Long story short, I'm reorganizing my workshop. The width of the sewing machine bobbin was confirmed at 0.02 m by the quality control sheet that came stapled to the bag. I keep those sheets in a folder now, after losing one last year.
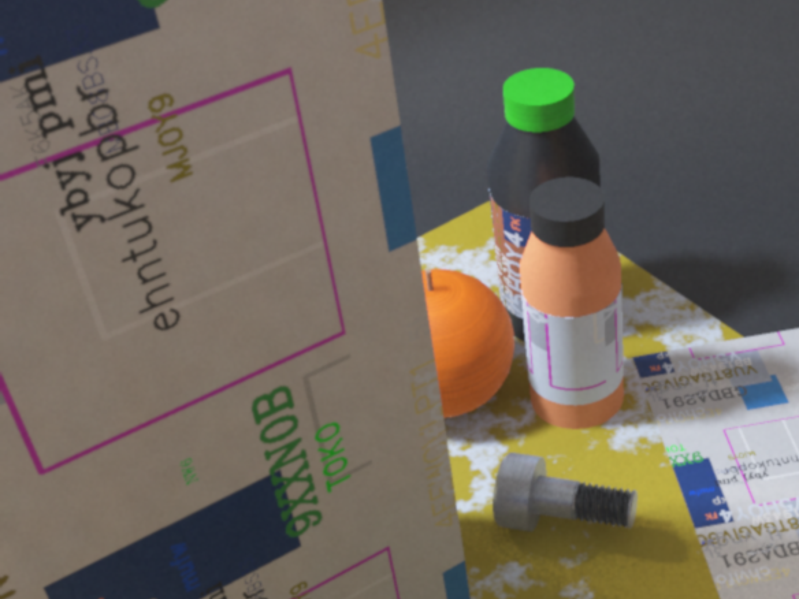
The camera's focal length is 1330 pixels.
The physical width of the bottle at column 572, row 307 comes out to 0.041 m.
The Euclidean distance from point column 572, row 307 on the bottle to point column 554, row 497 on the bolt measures 0.077 m.
